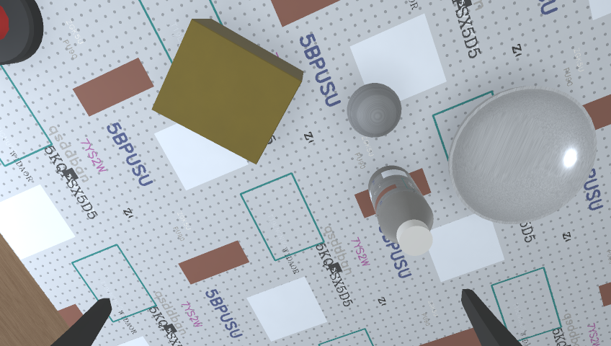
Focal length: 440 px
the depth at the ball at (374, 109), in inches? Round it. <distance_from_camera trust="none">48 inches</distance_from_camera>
17
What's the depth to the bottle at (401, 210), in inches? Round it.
16
